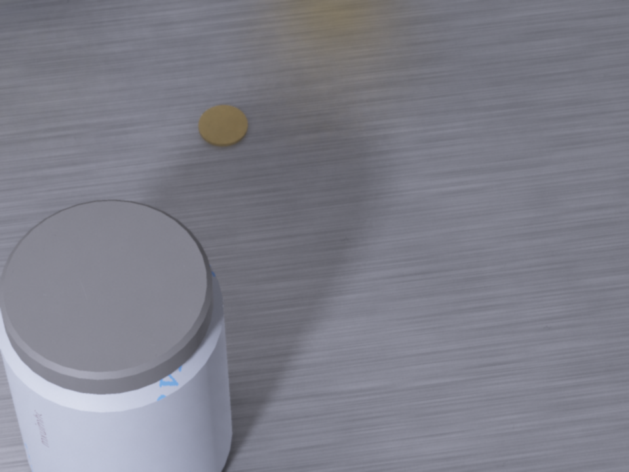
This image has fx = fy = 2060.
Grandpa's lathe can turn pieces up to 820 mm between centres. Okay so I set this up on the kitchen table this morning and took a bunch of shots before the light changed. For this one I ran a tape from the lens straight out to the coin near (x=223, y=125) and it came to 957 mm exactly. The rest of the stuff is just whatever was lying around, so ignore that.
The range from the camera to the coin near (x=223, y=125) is 957 mm.
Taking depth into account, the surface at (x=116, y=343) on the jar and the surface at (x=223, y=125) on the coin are 226 mm apart.
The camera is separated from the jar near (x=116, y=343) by 752 mm.
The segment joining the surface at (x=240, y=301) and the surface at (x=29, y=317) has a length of 164 mm.
